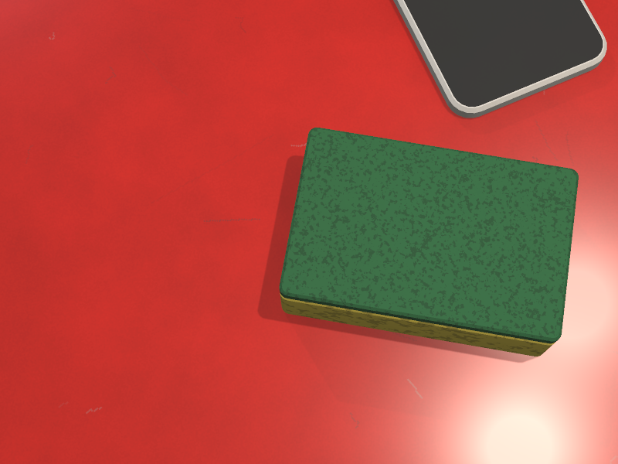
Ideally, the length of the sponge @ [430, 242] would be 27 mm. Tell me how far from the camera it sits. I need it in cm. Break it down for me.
True span ≈ 10.1 cm
Endpoints: (292, 220), (569, 265)
Span in the image = √((569 - 292)² + (265 - 220)²) = 281 px
Focal length ≈ 1060 px
Depth = focal length × true span / span in the image = 1060 × 10.1 / 281 = 38.1 cm
